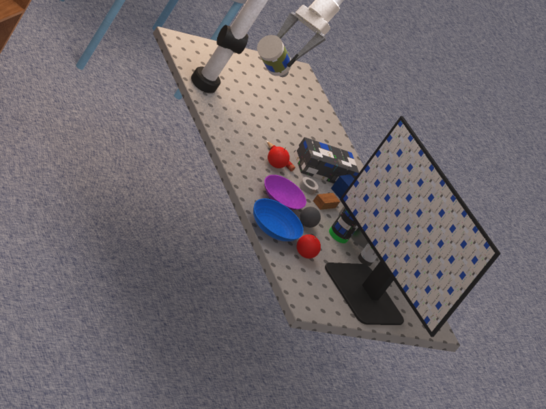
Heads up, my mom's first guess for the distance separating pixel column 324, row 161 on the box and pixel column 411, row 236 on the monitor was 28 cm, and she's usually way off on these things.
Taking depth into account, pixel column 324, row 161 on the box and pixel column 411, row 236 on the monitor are 52 cm apart.
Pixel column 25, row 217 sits 585 cm from the camera.
